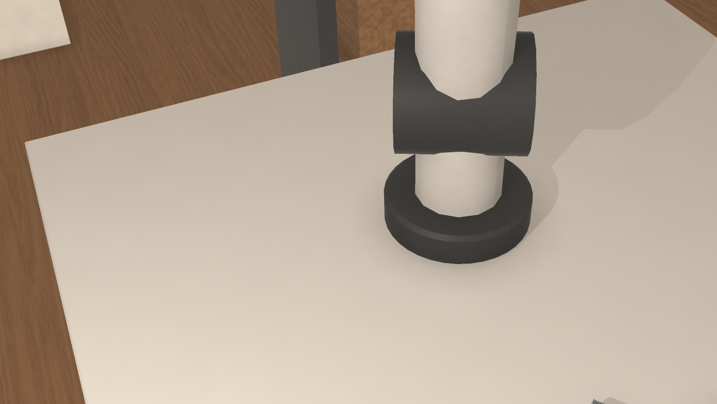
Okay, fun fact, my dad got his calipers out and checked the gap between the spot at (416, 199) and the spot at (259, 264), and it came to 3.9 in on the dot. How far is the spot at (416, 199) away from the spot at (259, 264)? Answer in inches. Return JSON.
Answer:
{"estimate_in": 3.9}
